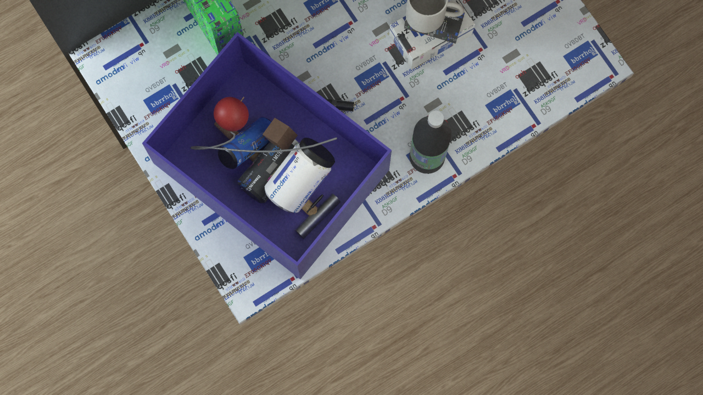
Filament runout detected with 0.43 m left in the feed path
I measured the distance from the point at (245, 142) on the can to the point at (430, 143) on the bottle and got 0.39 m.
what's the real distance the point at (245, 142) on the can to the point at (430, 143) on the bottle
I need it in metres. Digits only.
0.39
